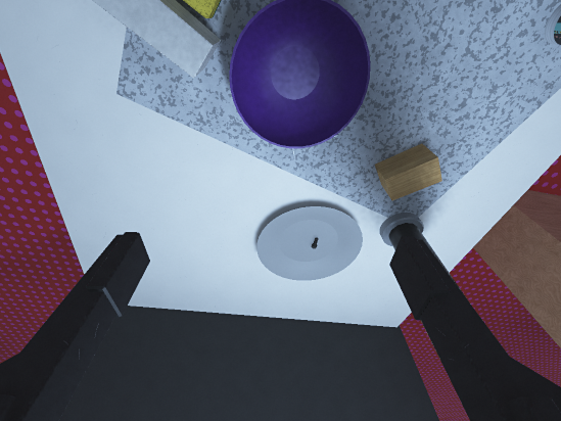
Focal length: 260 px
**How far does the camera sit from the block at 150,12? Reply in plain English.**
27 centimeters.

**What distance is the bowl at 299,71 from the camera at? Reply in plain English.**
Its depth is about 37.3 centimeters.

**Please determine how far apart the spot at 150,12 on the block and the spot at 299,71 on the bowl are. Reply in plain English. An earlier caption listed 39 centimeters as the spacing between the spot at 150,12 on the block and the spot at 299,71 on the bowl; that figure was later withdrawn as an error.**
Approximately 19.9 centimeters.

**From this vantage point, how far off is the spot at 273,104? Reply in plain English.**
Looks like 39.5 centimeters.

